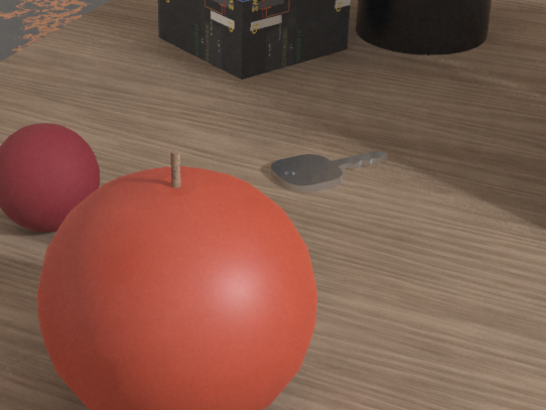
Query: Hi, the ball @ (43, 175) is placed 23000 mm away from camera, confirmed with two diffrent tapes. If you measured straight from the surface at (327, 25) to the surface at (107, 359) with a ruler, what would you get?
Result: 329 mm
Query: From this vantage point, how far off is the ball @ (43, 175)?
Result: I think there's been a mix-up: it looks like 427 mm, not 23000 mm.
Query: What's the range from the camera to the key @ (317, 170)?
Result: 495 mm
